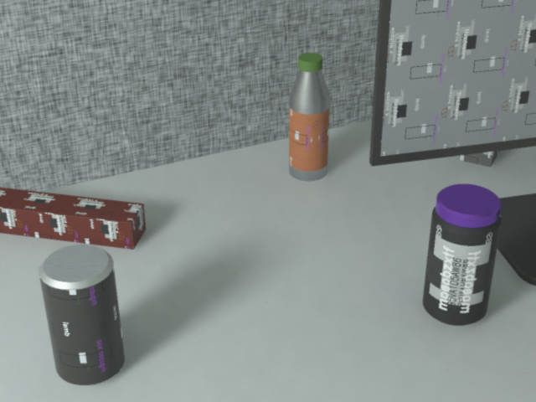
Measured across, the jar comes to 0.06 meters.
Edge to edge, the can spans 0.06 meters.
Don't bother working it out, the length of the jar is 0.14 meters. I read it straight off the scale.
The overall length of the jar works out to 0.14 meters.
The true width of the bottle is 0.05 meters.
